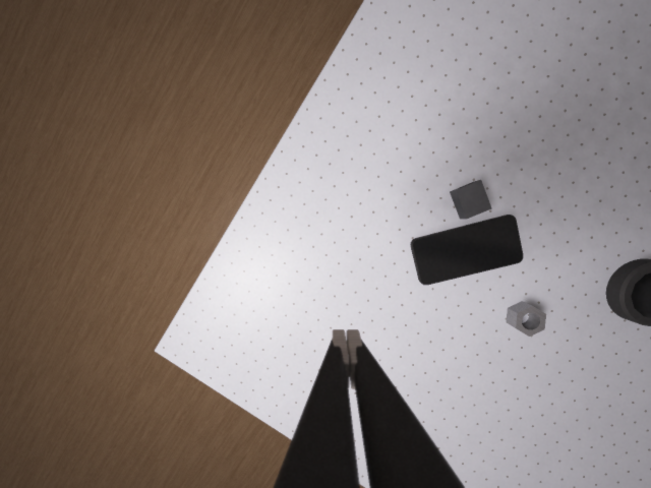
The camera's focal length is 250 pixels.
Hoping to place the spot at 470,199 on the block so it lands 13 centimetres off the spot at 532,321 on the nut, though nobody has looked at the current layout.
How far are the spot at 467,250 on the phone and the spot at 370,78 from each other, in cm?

27.3 centimetres

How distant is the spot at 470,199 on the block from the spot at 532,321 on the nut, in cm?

19.9 centimetres

